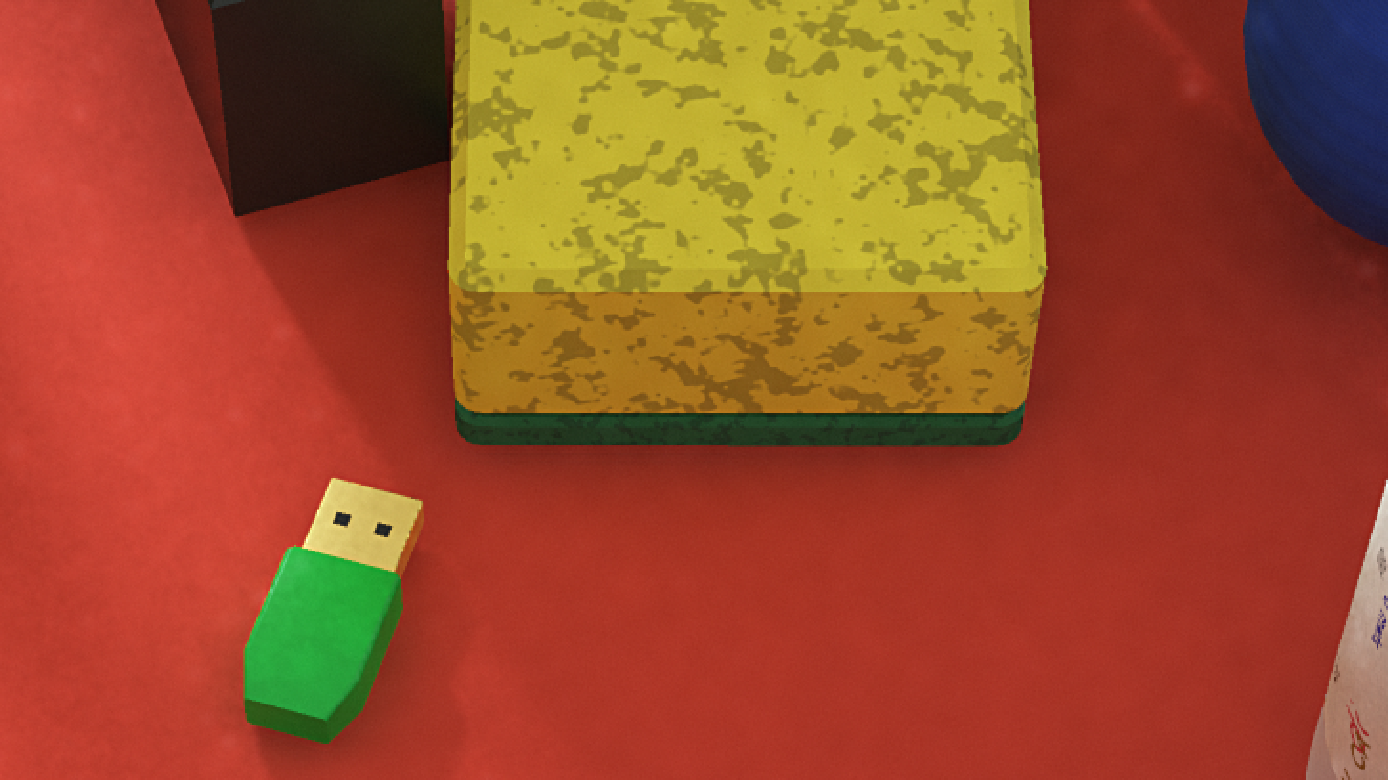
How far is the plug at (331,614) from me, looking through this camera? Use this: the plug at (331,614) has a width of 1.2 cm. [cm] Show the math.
Real span = 1.2 cm (given)
Opposite edges: (271, 586), (390, 634)
Apparent span = √((390 − 271)² + (634 − 586)²) = 128 px
Focal length ≈ 4090 px
Depth = focal length × real span ÷ apparent span = 4090 × 1.2 ÷ 128 = 38.3 cm
